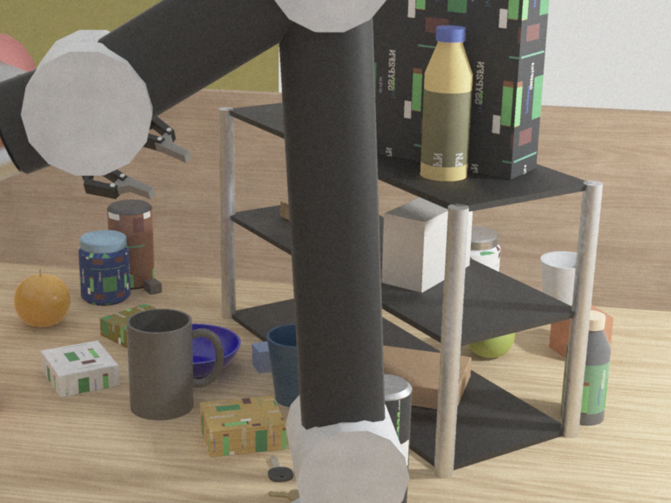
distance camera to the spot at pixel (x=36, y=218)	2108 mm
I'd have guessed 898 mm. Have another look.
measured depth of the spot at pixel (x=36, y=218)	2108 mm
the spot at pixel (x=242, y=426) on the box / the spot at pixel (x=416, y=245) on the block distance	278 mm
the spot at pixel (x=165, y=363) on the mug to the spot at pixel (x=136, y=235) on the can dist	421 mm
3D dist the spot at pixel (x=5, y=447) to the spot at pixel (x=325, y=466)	448 mm
